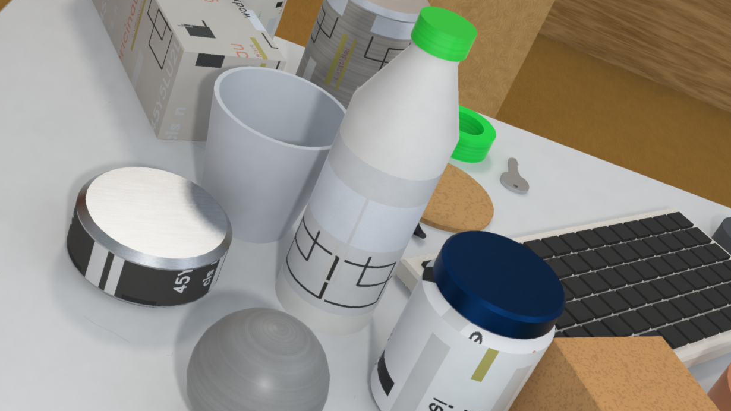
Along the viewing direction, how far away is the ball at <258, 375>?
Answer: about 18 inches
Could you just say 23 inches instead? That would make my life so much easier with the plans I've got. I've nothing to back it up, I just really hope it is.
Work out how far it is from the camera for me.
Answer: about 18 inches
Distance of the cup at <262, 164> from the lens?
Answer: about 23 inches
